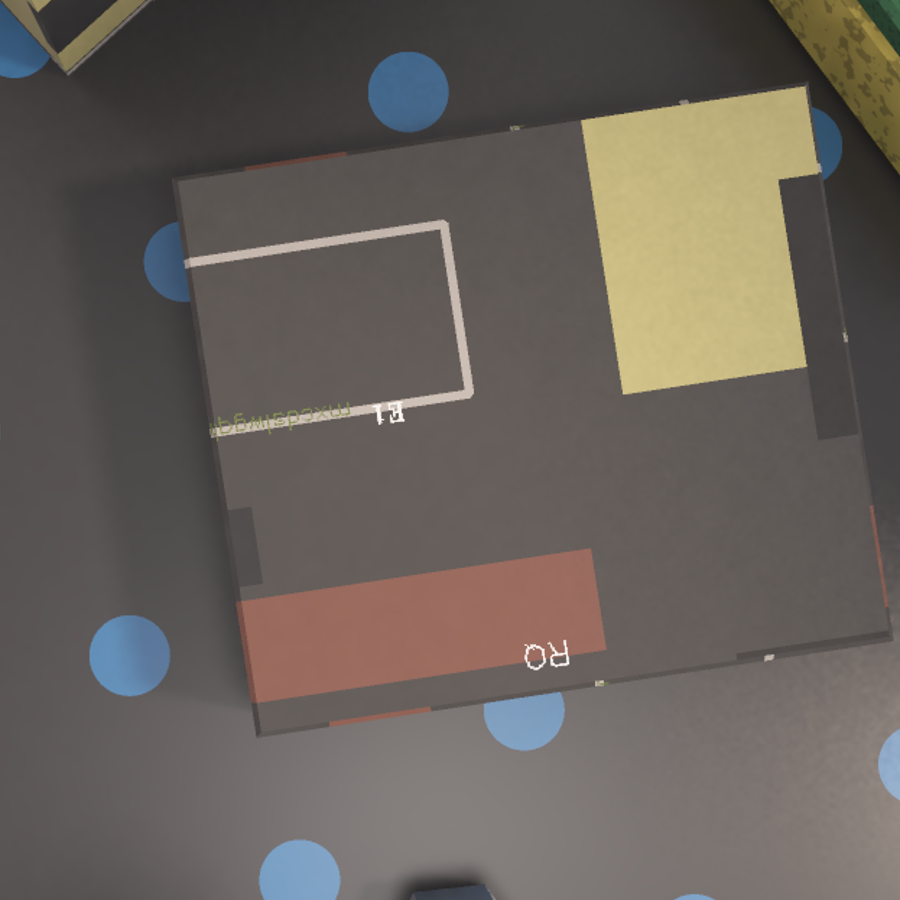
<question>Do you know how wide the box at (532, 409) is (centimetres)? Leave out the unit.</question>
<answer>8.8</answer>
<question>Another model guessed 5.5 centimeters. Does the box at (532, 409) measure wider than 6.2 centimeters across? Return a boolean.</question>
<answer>true</answer>
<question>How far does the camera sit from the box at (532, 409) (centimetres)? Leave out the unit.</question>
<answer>19.2</answer>
